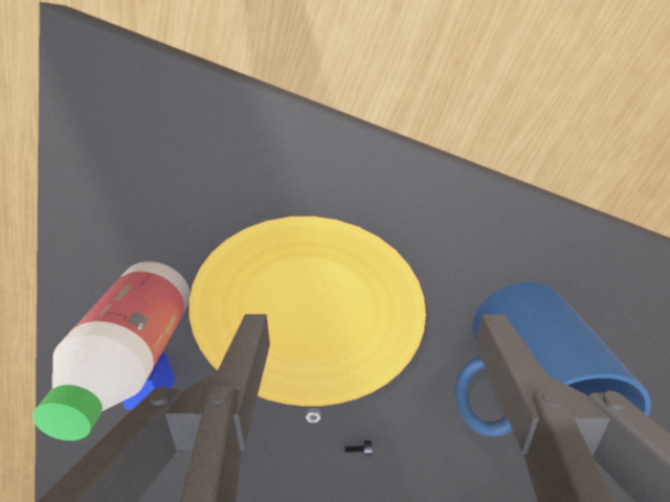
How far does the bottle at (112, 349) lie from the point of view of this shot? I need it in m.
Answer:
0.236 m
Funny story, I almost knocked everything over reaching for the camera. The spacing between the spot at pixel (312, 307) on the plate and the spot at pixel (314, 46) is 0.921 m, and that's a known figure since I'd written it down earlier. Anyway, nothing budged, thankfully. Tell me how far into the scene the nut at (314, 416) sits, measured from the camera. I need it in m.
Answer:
0.413 m
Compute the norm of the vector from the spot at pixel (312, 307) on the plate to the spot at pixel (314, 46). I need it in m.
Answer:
0.921 m
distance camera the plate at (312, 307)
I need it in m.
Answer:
0.344 m
